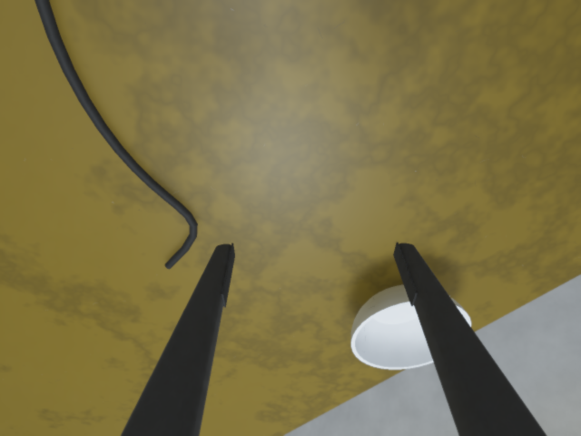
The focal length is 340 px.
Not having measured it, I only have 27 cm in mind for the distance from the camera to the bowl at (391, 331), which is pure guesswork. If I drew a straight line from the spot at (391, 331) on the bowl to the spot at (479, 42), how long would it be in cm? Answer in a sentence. I'd say 25.7 cm.
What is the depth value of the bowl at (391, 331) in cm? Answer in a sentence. I'd estimate 33.4 cm.
